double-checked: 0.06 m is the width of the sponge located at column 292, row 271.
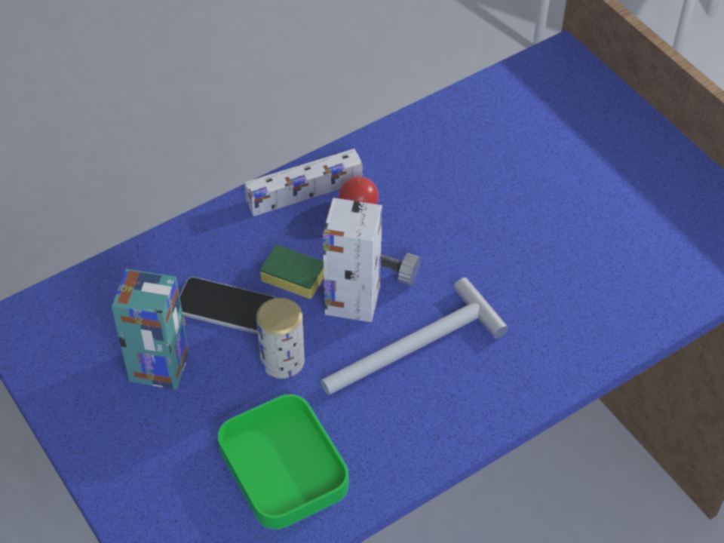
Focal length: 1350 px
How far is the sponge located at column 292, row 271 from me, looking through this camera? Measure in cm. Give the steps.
Actual size ≈ 6.0 cm (your figure)
Edge pixels: (285, 289), (299, 253)
Apparent size = √((299 - 285)² + (289 - 253)²) = 39 px
Depth = focal length · actual size / apparent size = 1350 · 6.0 / 39 = 207.7 cm
